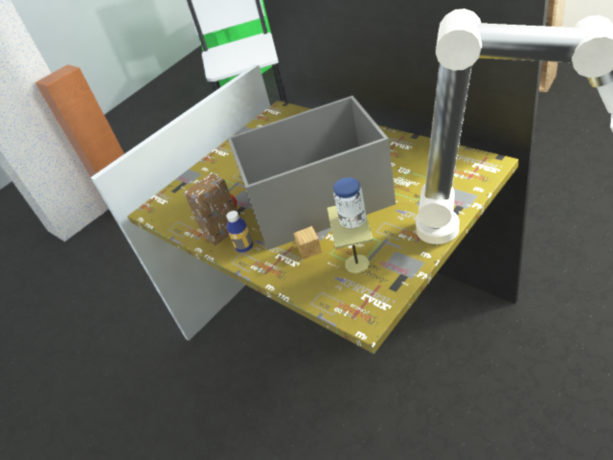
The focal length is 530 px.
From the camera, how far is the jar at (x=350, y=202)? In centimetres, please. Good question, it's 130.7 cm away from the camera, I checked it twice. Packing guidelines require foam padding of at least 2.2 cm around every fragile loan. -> 130.7 cm
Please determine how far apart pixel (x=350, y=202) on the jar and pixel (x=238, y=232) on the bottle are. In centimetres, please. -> 41.5 cm
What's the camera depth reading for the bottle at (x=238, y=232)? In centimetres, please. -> 157.7 cm
